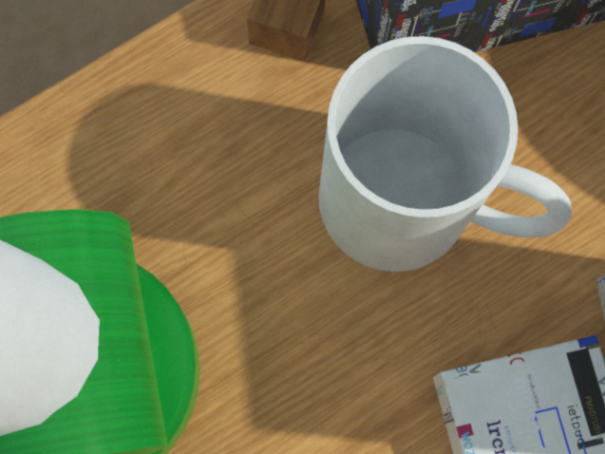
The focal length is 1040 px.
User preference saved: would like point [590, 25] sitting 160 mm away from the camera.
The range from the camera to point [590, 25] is 548 mm.
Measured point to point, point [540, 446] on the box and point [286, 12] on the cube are 238 mm apart.
